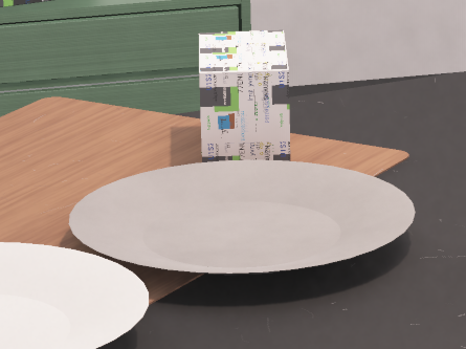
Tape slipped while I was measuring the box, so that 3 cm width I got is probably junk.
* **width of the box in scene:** 6 cm.
